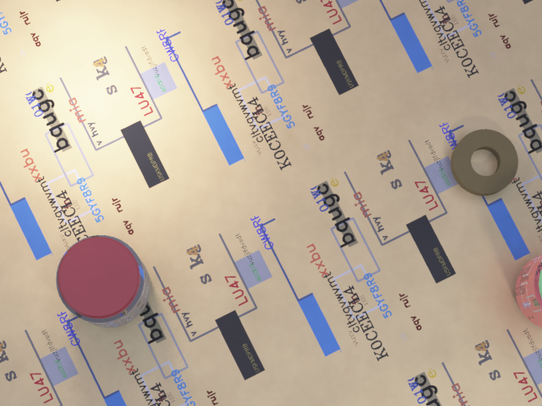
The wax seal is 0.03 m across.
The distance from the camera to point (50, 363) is 1.58 m.
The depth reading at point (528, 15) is 1.64 m.
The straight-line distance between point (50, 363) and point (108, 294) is 0.17 m.
